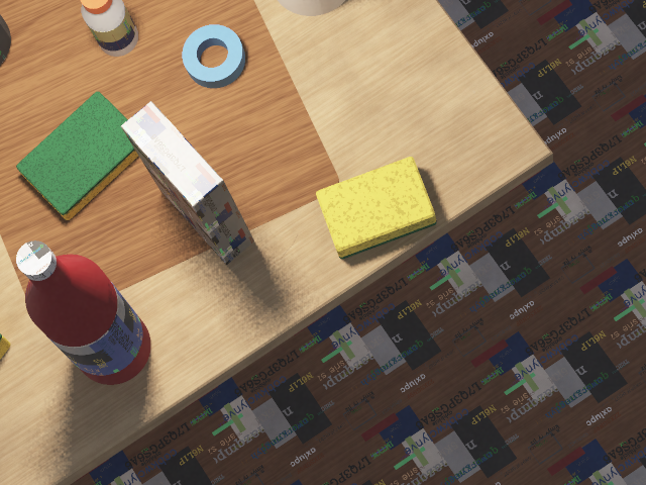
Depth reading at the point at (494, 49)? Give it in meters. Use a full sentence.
The point at (494, 49) sits 2.98 metres from the camera.

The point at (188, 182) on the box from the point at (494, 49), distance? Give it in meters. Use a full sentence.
Measured point to point, the point at (188, 182) on the box and the point at (494, 49) are 1.24 metres apart.

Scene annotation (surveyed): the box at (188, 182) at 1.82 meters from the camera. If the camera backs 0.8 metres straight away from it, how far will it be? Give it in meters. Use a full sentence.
It works out to 2.62 metres.

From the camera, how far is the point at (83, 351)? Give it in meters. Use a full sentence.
The point at (83, 351) has a depth from the camera of 1.84 metres.

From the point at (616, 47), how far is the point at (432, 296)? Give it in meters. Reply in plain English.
Straight-line distance, the point at (616, 47) to the point at (432, 296): 0.46 metres.

